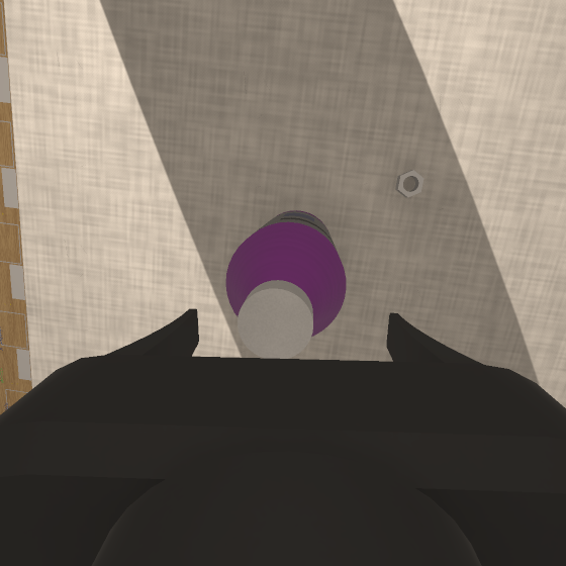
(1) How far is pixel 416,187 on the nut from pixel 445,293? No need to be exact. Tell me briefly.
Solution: Going straight from pixel 416,187 on the nut to pixel 445,293 covers 10 centimeters.
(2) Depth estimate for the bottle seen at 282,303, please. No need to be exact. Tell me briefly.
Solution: The distance between the lens and the bottle seen at 282,303 is 14 centimeters.
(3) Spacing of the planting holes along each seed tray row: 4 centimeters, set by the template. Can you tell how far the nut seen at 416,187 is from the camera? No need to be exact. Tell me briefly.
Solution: In camera coordinates, the nut seen at 416,187 has a depth of 30 centimeters.
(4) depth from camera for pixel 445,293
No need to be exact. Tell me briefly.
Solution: The distance from the camera to pixel 445,293 is 33 centimeters.
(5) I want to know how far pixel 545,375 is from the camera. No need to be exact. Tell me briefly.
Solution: The distance from the camera to pixel 545,375 is 34 centimeters.
